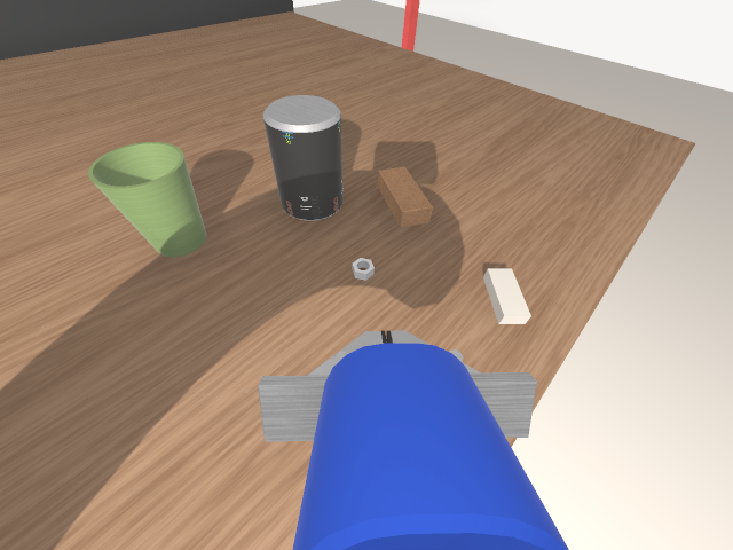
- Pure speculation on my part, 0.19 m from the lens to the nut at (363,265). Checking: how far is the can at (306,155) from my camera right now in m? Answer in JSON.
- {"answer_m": 0.3}
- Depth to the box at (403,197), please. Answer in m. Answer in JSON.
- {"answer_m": 0.362}
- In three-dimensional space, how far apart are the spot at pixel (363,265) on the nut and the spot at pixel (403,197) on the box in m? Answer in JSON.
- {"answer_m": 0.099}
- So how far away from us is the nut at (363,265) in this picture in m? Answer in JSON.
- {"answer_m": 0.32}
